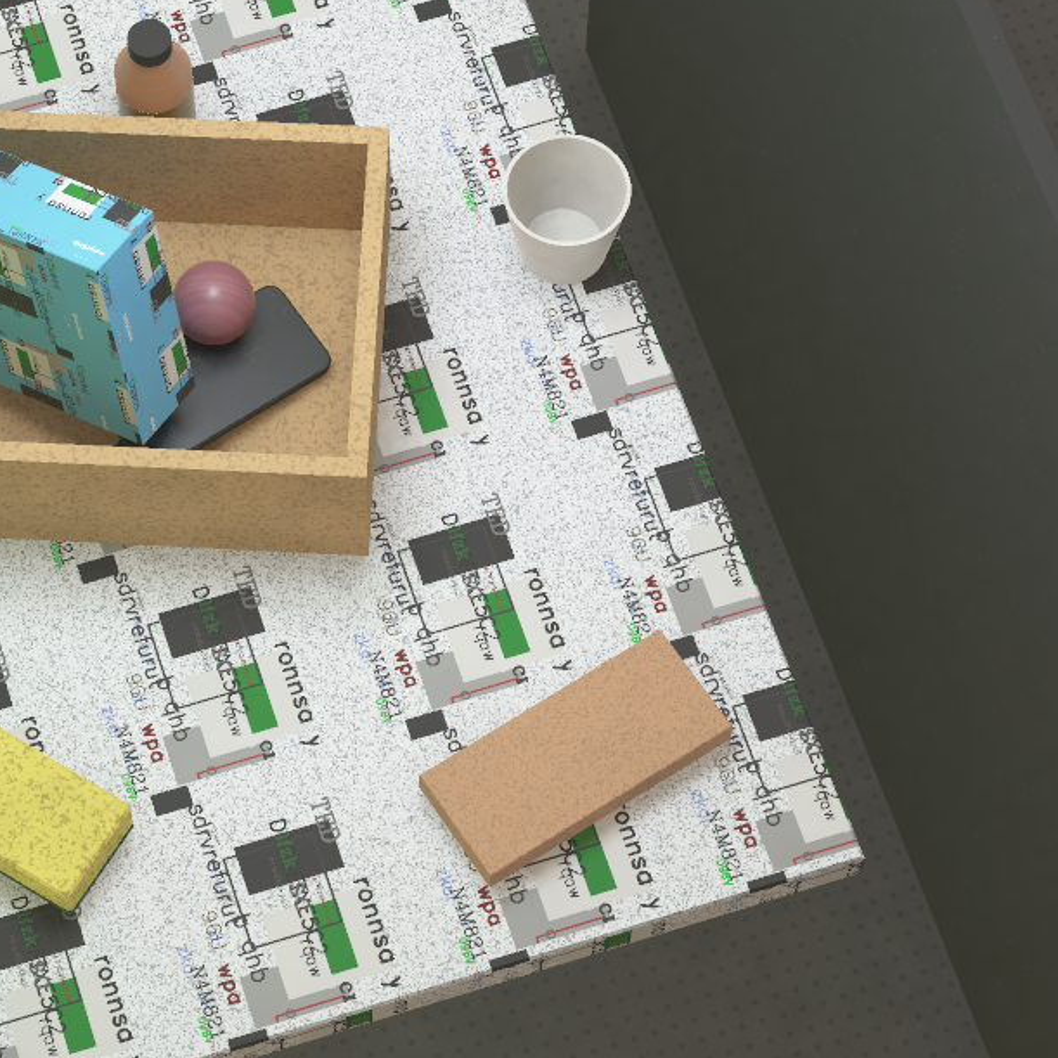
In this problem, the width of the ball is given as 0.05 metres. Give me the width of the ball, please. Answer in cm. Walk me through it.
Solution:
True size = 5.0 cm, as given
There's nothing to calculate: the width is 5.0 cm.
